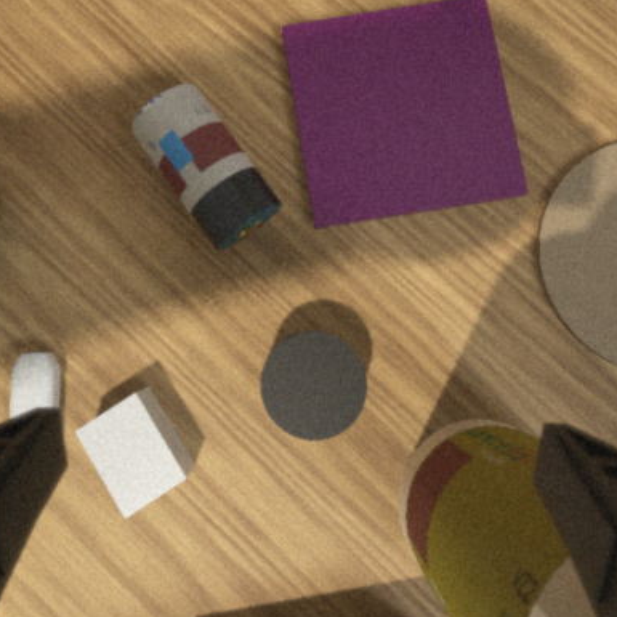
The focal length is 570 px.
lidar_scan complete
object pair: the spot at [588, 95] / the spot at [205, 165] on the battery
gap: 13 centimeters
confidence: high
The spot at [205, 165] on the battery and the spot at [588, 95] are 13 centimeters apart.
